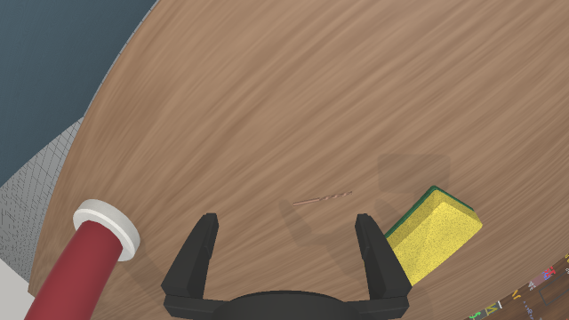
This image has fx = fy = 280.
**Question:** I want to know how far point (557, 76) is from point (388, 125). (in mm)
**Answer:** 188

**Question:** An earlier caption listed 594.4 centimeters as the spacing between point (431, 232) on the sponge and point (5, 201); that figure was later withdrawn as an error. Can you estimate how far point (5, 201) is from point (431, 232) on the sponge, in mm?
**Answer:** 2866

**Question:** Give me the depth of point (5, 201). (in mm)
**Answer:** 1519

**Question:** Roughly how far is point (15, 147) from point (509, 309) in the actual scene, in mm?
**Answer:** 1372

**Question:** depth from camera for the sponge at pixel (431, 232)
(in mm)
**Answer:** 228

